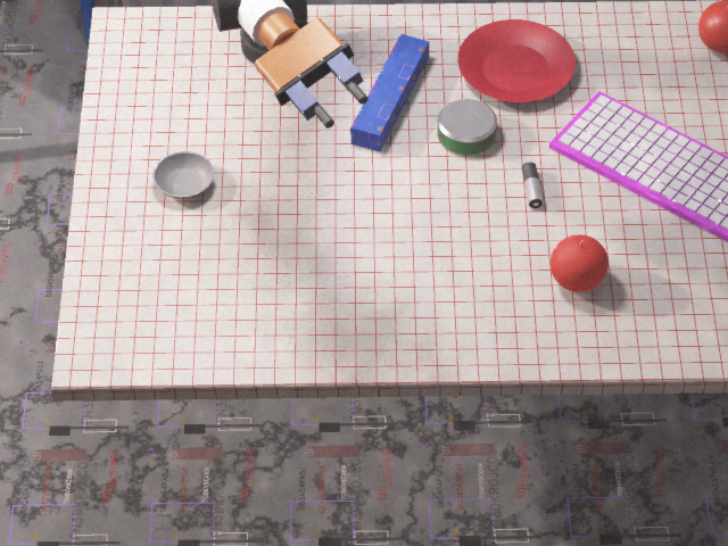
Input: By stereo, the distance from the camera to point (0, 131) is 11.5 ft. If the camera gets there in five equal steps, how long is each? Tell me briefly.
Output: That comes to 2.3 ft.
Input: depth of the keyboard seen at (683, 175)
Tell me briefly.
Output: The z-distance from the camera to the keyboard seen at (683, 175) is 8.7 ft.
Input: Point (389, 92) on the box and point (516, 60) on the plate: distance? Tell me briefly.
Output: From point (389, 92) on the box to point (516, 60) on the plate it is 0.7 ft.
